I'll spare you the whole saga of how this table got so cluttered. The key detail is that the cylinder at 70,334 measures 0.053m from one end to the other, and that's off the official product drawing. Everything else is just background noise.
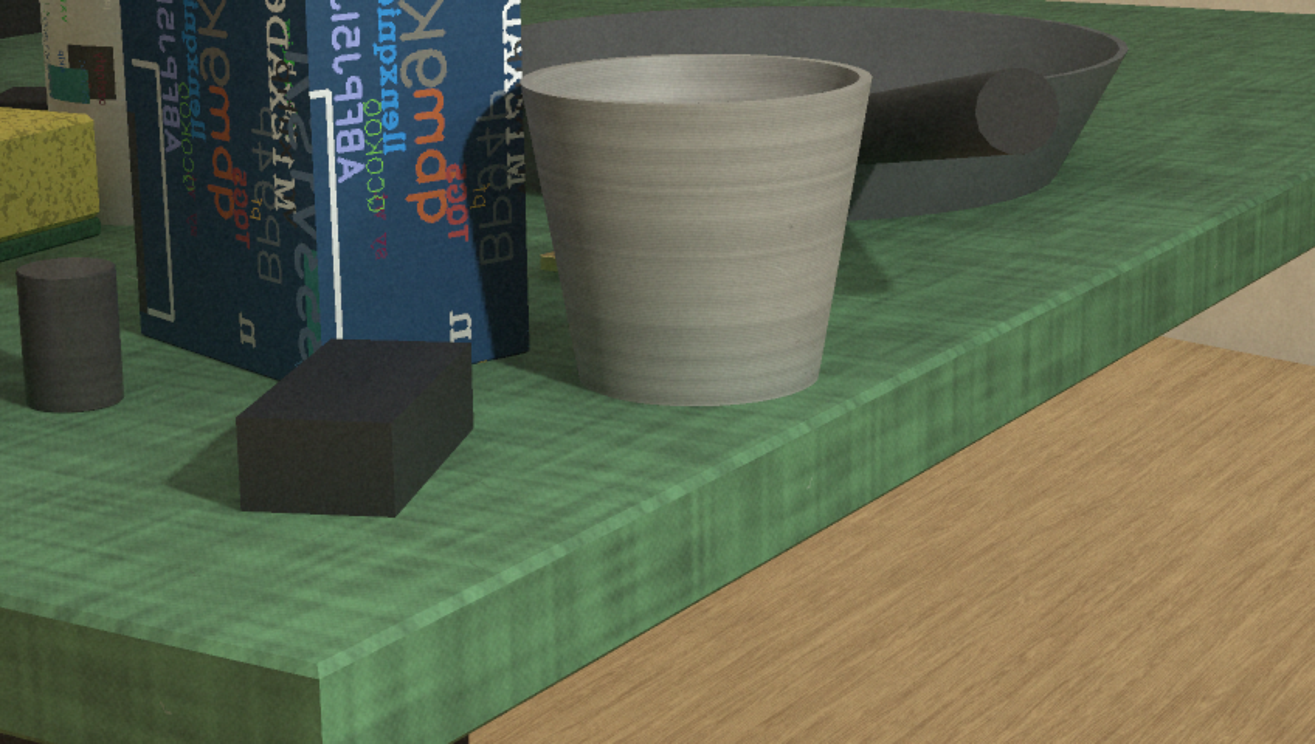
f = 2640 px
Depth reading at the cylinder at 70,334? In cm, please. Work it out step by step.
True size = 5.3 cm, as given
Edge pixels: (64, 257), (75, 410)
Size in the image = sqrt((75 - 64)^2 + (410 - 257)^2) = 153 px
Depth = focal length * true size / size in the image = 2640 * 5.3 / 153 = 91.5 cm
